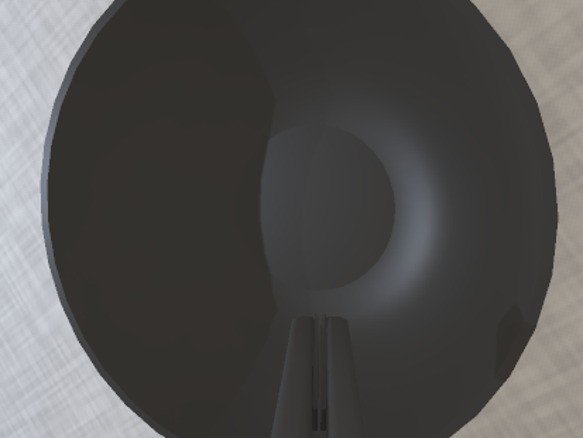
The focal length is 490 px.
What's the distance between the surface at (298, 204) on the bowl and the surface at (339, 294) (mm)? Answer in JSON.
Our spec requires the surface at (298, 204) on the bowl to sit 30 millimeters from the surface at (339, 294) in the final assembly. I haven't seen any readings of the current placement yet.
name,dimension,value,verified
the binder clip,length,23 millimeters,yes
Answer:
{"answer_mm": 39}
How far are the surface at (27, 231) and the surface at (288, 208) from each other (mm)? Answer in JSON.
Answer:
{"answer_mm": 143}
